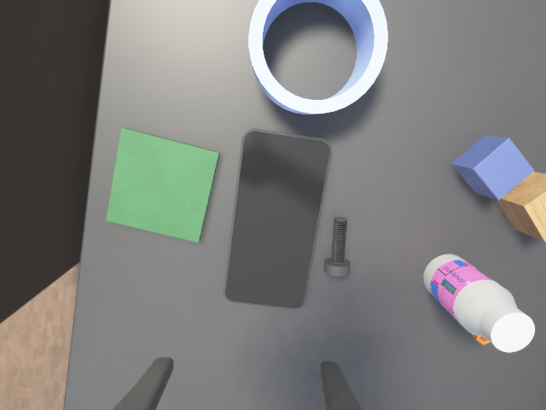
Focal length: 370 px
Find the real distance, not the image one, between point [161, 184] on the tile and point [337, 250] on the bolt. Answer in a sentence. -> My estimate is 15.9 cm.
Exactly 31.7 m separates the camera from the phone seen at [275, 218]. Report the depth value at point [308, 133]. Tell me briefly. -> Maybe 30.9 cm.
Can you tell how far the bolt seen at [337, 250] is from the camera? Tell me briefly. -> Roughly 31.6 cm from the viewpoint.
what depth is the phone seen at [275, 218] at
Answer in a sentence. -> 31.7 m can't be right. It looks like about 31.7 cm.
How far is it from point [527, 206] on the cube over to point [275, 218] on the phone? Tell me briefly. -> About 20 cm.
